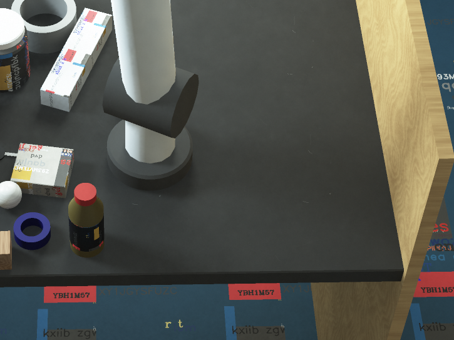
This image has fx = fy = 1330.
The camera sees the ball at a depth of 1.9 metres.
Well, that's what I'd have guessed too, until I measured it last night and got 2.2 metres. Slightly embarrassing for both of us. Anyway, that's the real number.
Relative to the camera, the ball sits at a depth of 2.2 metres.
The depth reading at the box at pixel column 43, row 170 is 2.25 metres.
